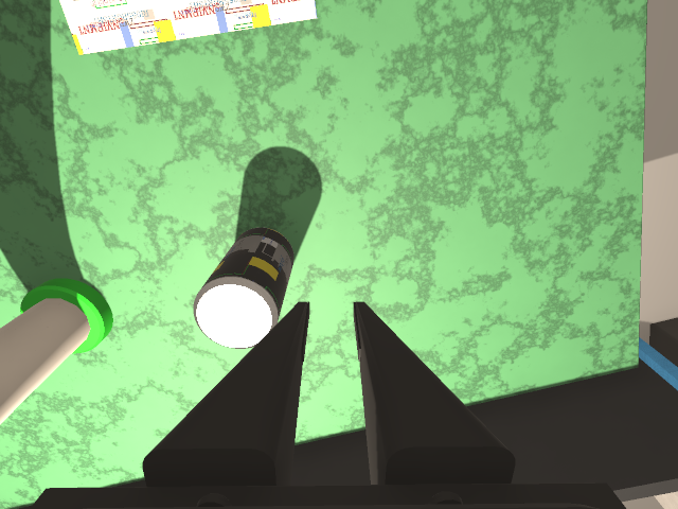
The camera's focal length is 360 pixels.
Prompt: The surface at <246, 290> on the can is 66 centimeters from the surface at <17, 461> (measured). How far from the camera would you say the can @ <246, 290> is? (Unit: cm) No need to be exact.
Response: About 33 centimeters

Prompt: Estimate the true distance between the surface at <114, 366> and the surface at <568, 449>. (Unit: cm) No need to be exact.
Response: About 66 centimeters

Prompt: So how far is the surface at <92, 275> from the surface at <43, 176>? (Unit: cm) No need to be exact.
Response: About 14 centimeters

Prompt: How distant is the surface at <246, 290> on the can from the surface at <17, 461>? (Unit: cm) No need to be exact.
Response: 66 centimeters

